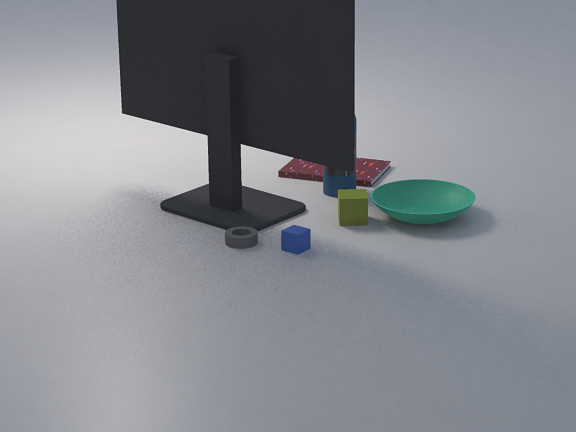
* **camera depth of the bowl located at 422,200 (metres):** 2.79
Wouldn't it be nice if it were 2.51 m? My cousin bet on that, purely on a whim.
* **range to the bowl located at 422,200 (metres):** 2.79
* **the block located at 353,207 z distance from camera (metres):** 2.69
